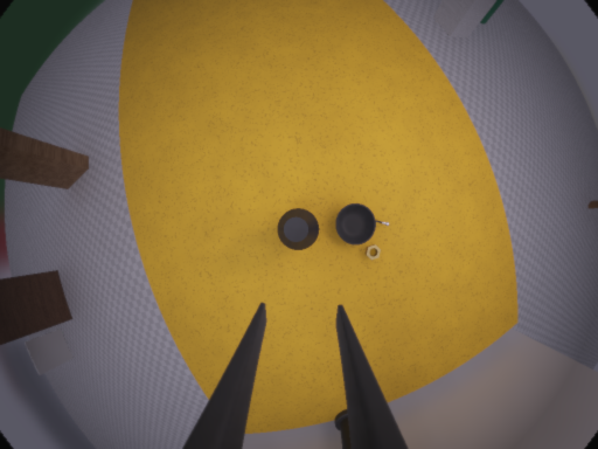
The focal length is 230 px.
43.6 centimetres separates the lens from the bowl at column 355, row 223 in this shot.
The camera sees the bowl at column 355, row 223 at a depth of 43.6 centimetres.
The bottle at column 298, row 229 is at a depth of 28.1 centimetres.
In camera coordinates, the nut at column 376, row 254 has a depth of 42.6 centimetres.
